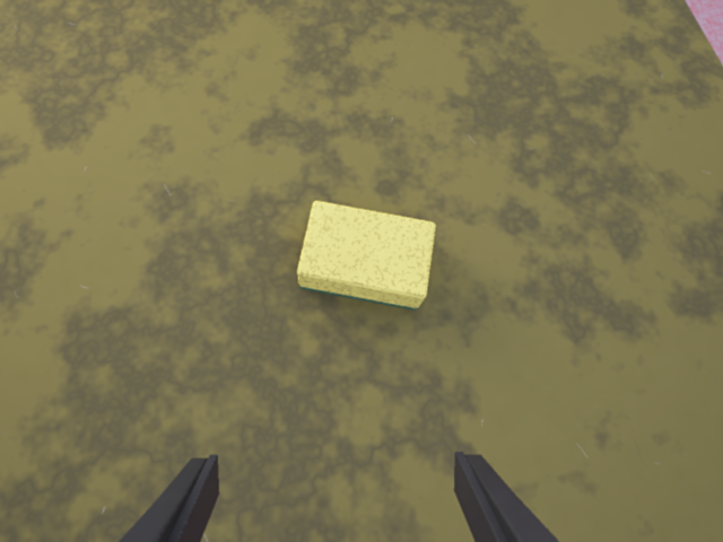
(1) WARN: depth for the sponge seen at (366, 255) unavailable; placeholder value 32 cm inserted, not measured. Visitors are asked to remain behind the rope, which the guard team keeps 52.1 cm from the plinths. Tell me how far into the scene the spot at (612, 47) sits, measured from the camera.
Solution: 54.5 cm
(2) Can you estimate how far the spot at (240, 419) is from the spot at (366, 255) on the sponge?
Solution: 16.1 cm
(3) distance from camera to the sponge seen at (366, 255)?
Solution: 40.2 cm
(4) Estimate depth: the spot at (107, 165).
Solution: 45.4 cm
